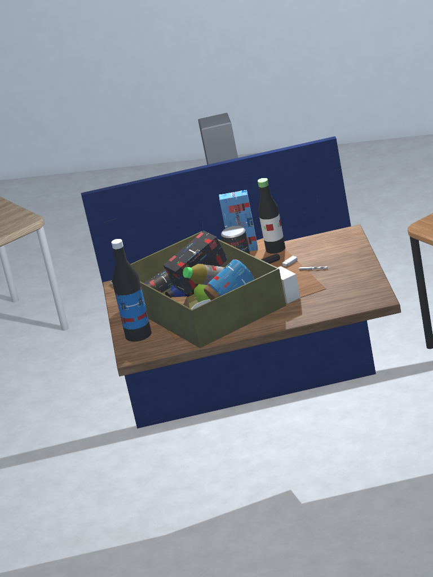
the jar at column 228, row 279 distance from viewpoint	5.21m.
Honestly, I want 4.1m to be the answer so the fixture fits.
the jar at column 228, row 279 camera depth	5.21m.
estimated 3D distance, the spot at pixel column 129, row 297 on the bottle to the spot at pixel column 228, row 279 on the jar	0.28m.
